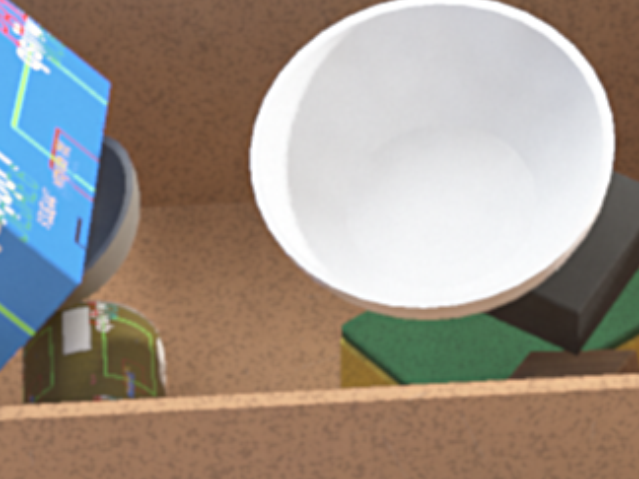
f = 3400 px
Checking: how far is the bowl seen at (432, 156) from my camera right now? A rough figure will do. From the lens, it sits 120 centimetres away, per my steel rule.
120 centimetres
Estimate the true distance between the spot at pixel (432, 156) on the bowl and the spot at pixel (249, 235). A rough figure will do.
19 centimetres
